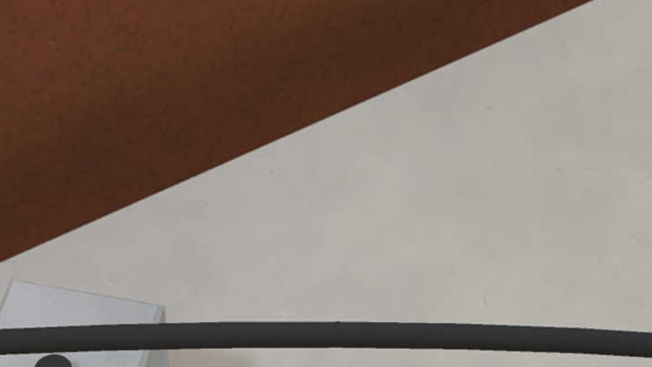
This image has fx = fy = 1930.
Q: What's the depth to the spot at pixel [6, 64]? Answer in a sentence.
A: The spot at pixel [6, 64] sits 75.9 cm from the camera.
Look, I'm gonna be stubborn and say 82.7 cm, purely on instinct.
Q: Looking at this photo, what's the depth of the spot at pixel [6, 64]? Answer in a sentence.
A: The distance from the camera to the spot at pixel [6, 64] is 75.9 cm.
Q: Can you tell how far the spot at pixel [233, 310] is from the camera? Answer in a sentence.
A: The z-distance from the camera to the spot at pixel [233, 310] is 74.8 cm.
